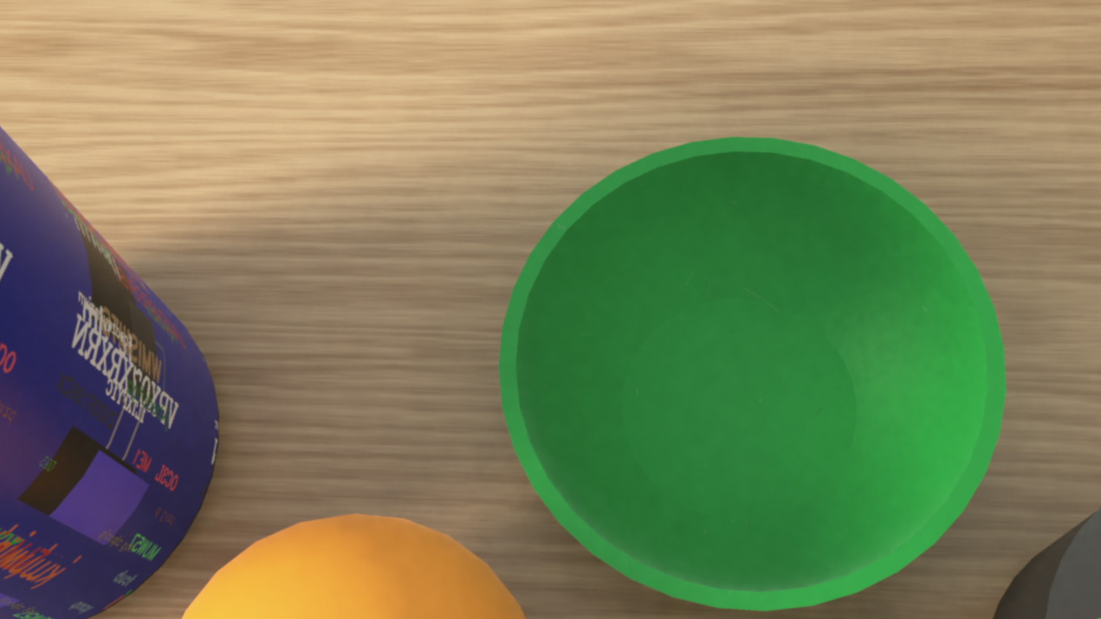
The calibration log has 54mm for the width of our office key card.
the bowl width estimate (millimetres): 85
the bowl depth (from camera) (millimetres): 256
